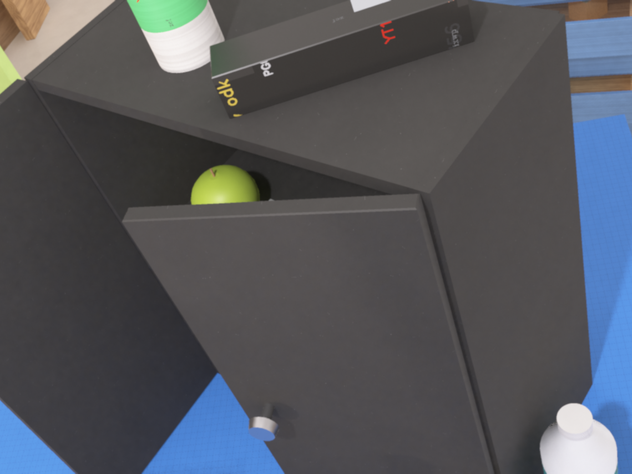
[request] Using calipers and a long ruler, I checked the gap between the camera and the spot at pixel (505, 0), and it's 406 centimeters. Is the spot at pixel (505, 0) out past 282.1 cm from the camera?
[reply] Yes.
